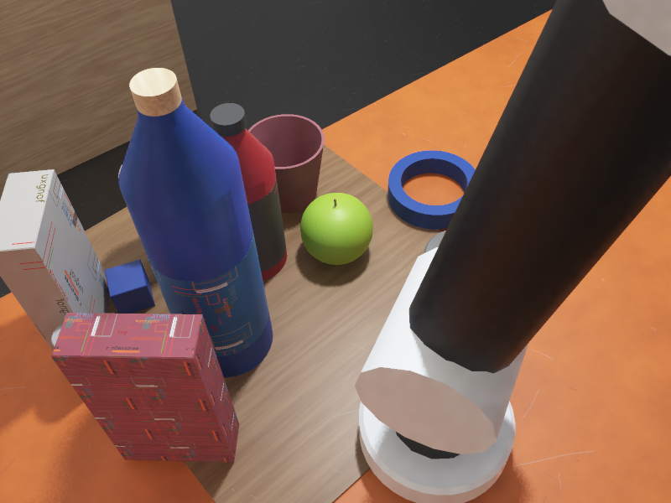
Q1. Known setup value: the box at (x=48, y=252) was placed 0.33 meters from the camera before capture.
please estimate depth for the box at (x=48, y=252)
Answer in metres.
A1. 0.33

